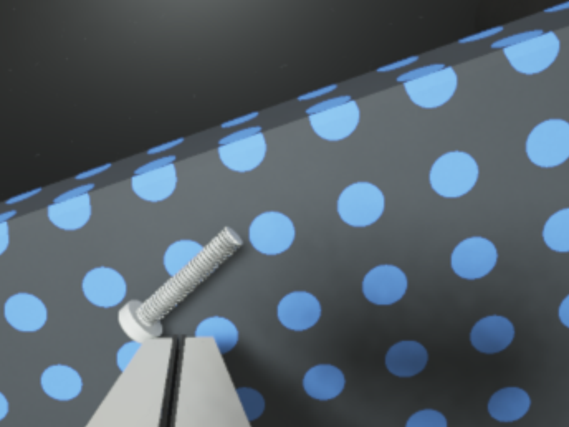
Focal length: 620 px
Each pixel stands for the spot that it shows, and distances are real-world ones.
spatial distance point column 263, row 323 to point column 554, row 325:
6.2 cm.
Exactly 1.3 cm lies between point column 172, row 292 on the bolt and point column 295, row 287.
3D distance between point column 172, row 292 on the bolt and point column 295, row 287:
1.3 cm.
